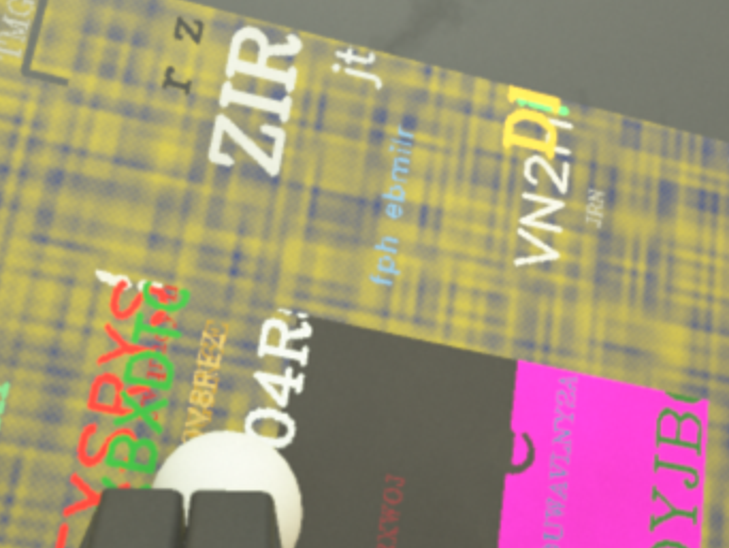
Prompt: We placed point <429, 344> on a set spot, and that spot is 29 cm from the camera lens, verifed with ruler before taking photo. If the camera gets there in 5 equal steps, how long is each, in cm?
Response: 5.8

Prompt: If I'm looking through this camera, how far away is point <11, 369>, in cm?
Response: 24.6

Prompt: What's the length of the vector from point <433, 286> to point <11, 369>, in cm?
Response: 13.7

